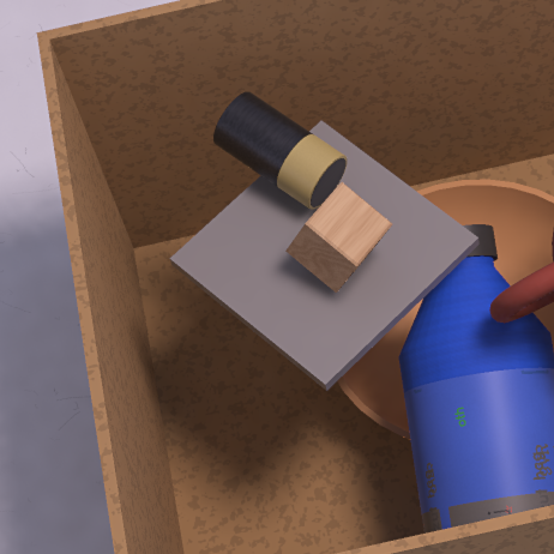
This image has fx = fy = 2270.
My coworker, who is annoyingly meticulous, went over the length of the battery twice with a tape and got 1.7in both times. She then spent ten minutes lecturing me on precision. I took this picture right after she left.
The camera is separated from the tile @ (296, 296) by 28.5in.
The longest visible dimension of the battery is 1.7in.
